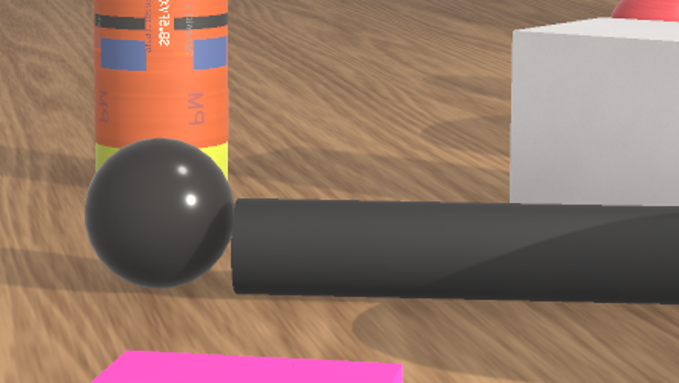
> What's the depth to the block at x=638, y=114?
659 mm
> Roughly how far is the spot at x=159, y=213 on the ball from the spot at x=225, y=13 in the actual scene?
186 mm
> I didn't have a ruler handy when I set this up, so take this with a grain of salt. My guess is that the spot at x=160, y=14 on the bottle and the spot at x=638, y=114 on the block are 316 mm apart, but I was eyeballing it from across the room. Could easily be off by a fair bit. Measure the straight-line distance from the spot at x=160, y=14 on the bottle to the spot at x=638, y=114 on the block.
161 mm
